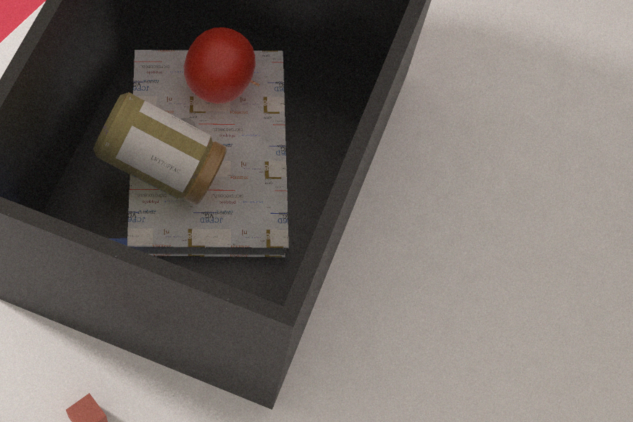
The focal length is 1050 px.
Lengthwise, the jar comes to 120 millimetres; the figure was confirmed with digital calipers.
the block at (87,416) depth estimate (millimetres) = 1010
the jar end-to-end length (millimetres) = 120
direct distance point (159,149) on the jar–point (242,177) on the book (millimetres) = 119
